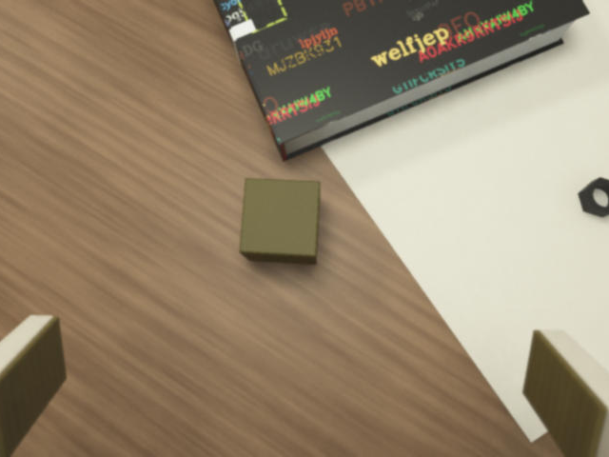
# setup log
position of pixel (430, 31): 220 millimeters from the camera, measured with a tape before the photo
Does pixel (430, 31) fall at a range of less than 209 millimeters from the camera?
Nope.

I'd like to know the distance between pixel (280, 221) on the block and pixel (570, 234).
I get 123 millimeters.

